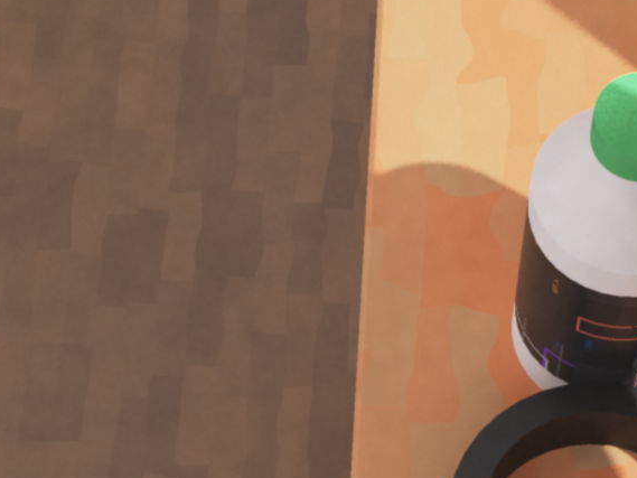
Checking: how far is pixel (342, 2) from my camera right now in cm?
around 214.9 centimeters
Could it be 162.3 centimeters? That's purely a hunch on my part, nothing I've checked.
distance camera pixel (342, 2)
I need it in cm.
around 214.9 centimeters
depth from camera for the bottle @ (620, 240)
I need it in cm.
around 84.5 centimeters
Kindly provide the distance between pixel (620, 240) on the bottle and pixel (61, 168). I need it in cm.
around 126.3 centimeters
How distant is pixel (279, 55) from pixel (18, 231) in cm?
around 23.9 centimeters
